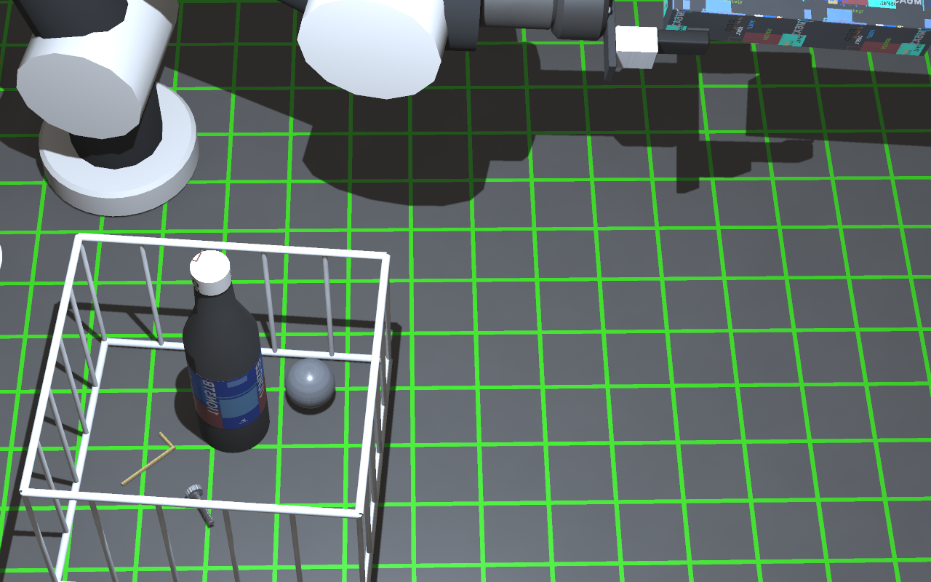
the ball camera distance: 1.61 m
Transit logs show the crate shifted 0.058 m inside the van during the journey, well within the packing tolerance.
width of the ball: 0.04 m
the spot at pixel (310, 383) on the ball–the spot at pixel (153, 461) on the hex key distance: 0.15 m
